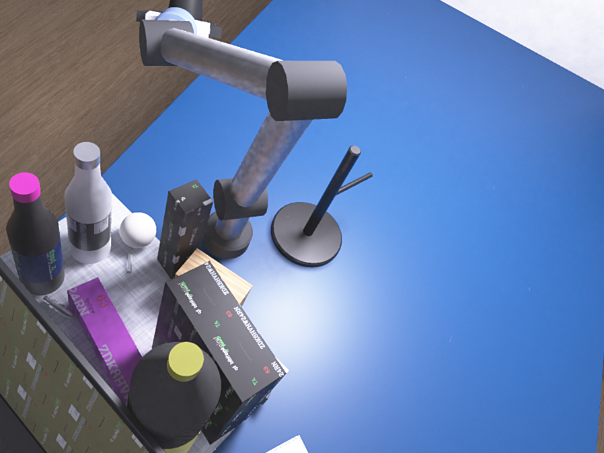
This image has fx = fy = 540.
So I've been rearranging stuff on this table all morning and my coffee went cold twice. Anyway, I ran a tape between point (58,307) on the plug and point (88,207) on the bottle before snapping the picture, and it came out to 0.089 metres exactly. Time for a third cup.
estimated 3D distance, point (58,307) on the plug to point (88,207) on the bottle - 0.089 metres
